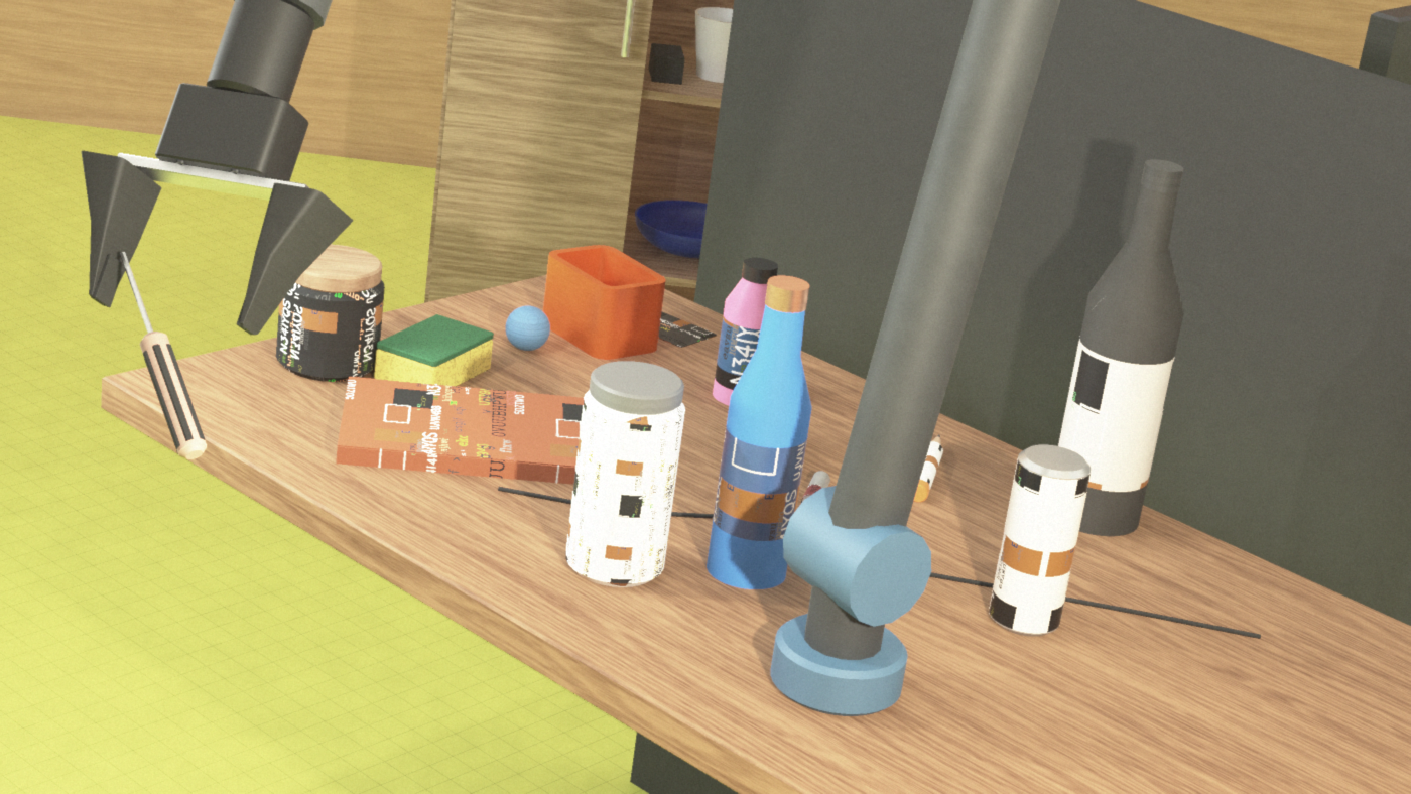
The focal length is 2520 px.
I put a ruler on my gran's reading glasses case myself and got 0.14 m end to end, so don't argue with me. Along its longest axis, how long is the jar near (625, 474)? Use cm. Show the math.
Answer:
Distance from the camera ≈ 182.0 cm
Endpoints: (613, 585), (639, 362)
Span in pixels = √((639 - 613)² + (585 - 362)²) = 225 px
True span = distance from the camera · span in pixels / focal length = 182.0 · 225 / 2520 = 16.2 cm
